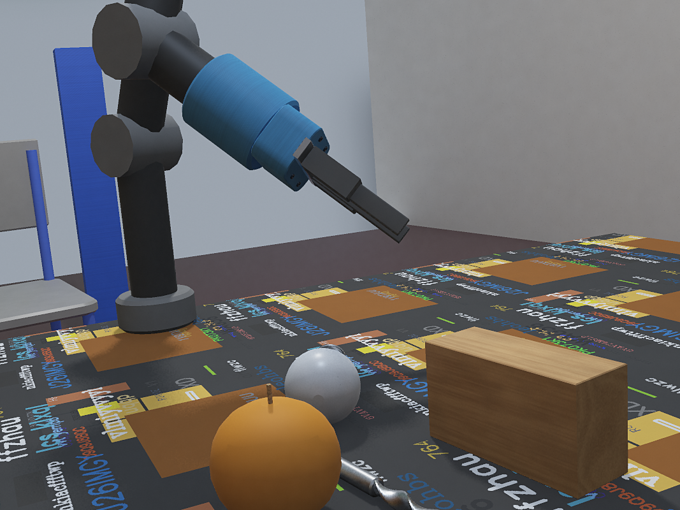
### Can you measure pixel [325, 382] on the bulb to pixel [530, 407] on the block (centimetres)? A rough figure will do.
14

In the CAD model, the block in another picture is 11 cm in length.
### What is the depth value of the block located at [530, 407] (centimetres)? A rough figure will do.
42

